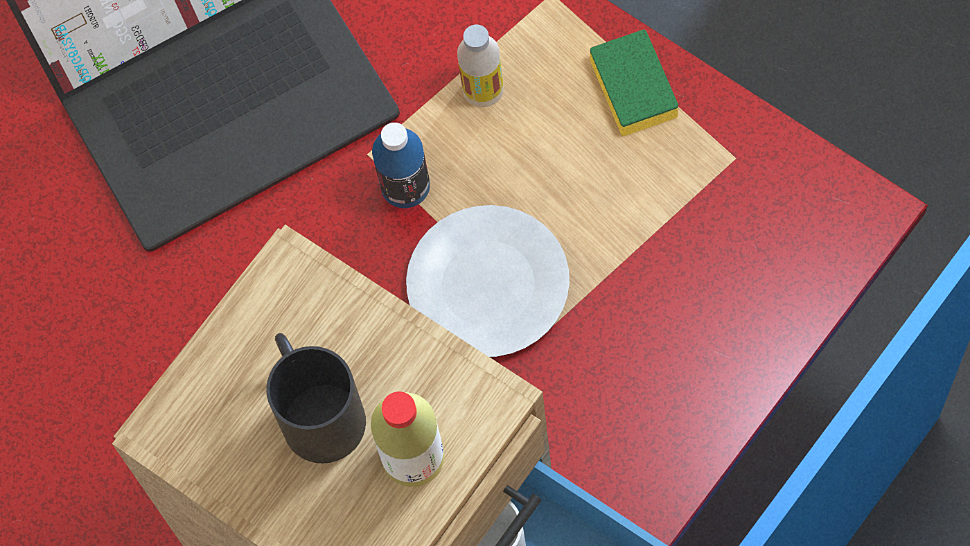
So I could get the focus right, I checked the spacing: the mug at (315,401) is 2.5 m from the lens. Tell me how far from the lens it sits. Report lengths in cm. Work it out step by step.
Distance from the camera = 250.0 cm (from the question)
So the depth is 250.0 cm.
